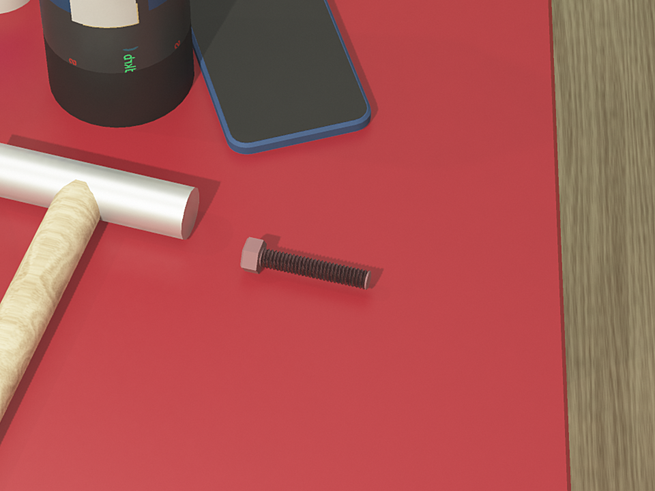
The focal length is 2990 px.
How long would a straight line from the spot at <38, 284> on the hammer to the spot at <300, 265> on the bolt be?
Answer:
about 0.4 ft
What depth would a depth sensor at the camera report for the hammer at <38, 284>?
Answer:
about 4.7 ft
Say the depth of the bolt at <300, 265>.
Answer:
about 4.8 ft
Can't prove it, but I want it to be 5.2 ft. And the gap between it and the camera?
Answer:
about 4.8 ft
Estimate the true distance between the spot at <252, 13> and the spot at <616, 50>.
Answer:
about 4.4 ft
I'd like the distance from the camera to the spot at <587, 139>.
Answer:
about 9.2 ft
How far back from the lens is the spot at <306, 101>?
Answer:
about 5 ft
